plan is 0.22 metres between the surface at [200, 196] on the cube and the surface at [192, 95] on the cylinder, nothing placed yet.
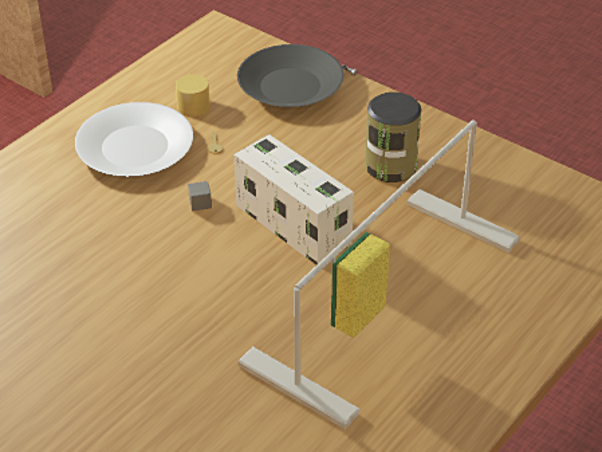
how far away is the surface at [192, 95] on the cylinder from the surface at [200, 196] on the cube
0.21 metres.

